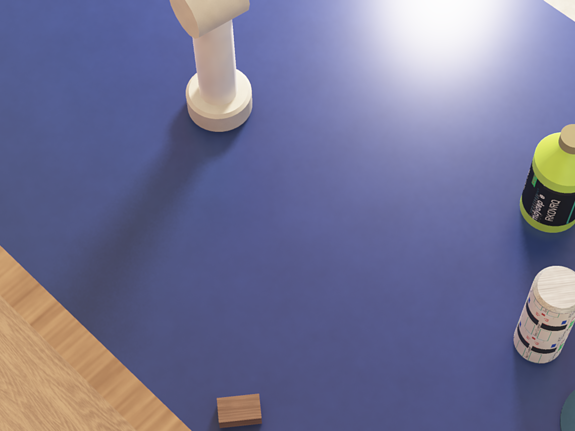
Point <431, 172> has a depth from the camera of 55.6 inches.
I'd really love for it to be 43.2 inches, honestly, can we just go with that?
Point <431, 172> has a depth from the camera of 55.6 inches.
